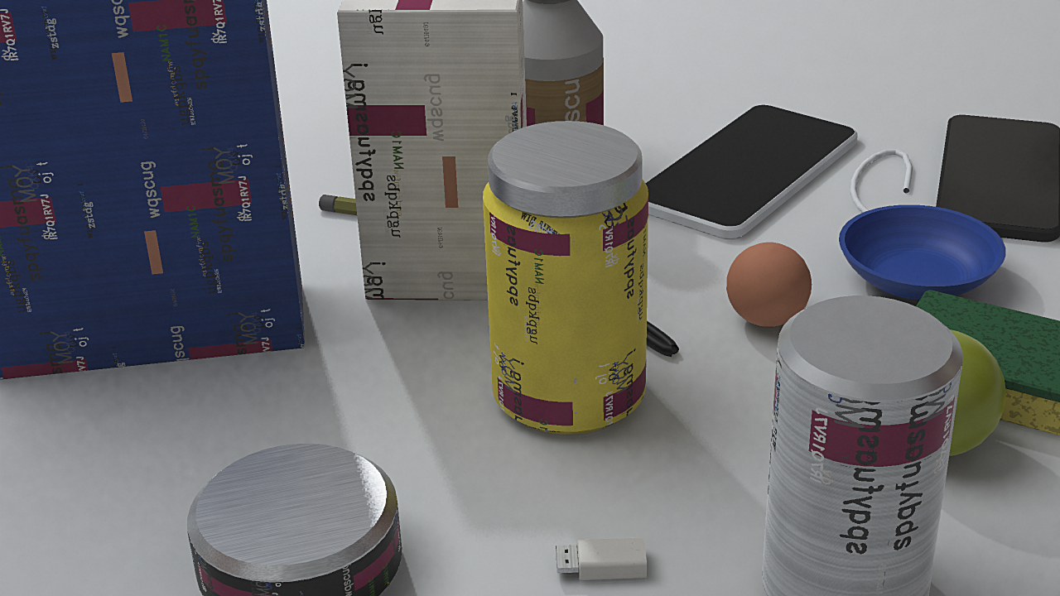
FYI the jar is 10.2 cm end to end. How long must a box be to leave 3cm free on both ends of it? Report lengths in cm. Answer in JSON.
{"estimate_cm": 16.2}
